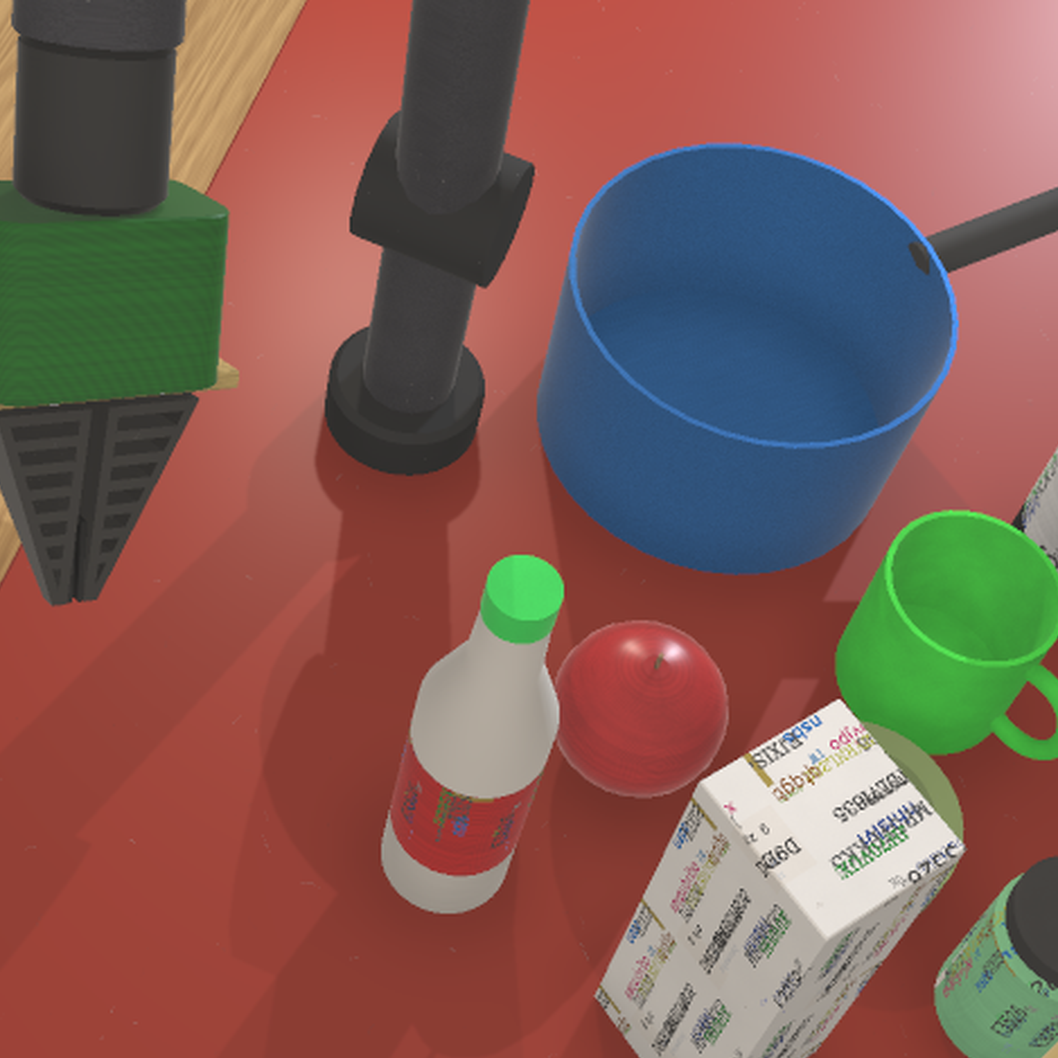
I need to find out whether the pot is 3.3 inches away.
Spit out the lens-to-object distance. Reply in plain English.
It's about 48 inches away.
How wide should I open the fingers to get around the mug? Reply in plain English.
Around 4.1 inches, I'd say.
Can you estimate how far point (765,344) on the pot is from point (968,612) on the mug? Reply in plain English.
Approximately 7.8 inches.
